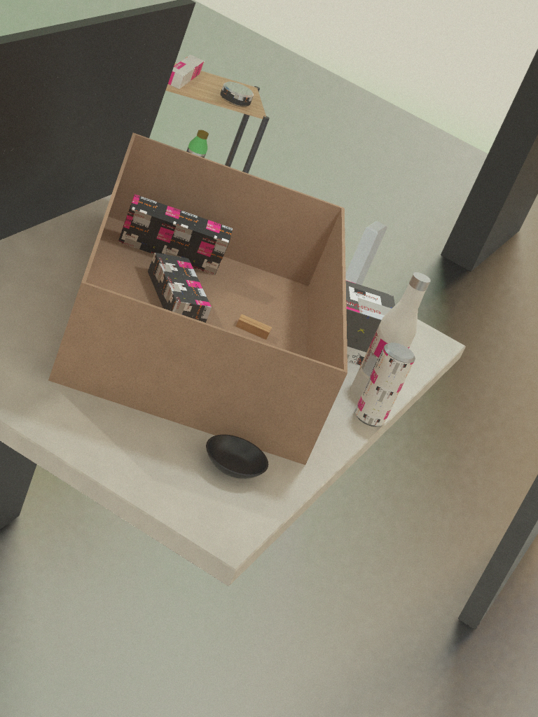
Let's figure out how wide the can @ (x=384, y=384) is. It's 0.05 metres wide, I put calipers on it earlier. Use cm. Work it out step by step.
Actual size = 5.0 cm (as stated)
Answer: 5.0 cm
